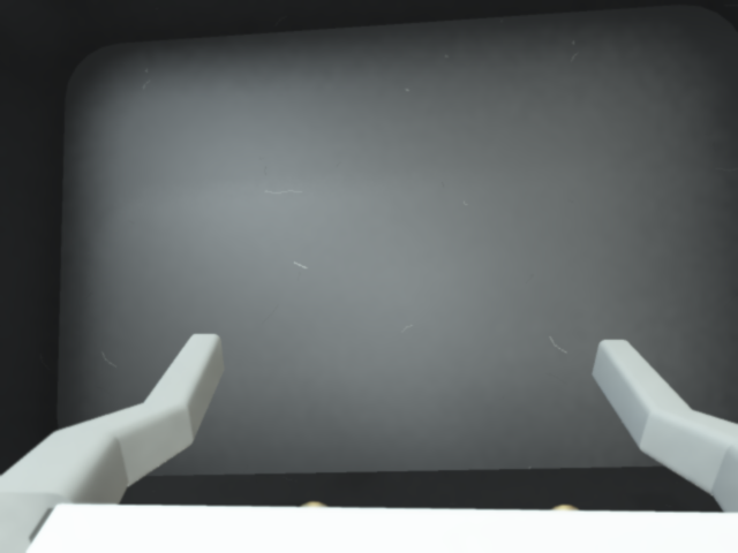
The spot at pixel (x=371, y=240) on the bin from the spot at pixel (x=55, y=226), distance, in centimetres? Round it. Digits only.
12

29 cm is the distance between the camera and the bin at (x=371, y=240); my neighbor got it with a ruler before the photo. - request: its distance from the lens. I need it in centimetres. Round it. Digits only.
29

